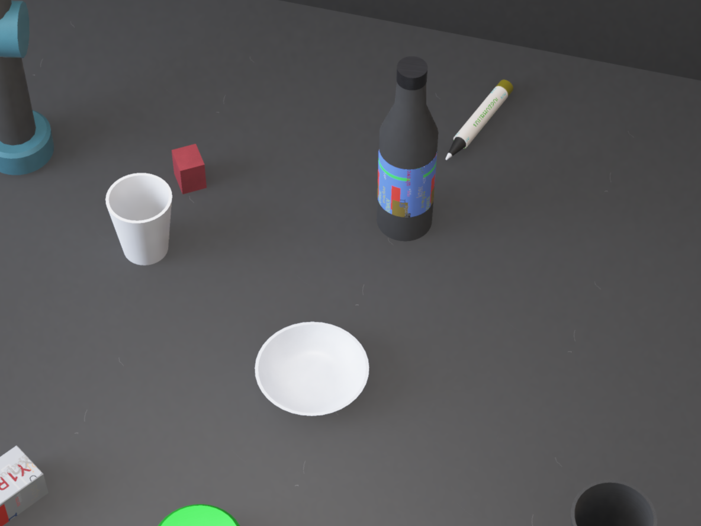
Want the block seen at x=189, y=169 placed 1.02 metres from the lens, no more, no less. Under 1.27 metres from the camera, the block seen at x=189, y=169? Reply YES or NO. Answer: NO
